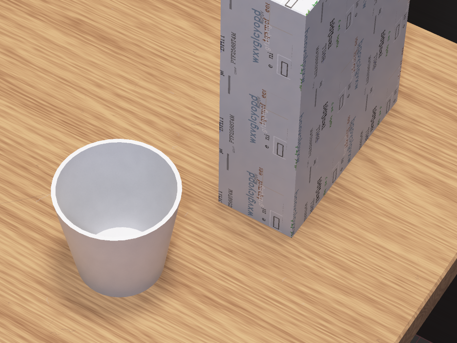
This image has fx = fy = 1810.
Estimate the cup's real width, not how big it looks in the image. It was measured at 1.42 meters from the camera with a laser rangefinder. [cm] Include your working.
Depth ≈ 142.0 cm, as given
Opposite edges: (52, 201), (172, 230)
Size in pixels = sqrt((172 - 52)^2 + (230 - 201)^2) = 123 px
Real size = depth * size in pixels / focal length = 142.0 * 123 / 1810 = 9.6 cm
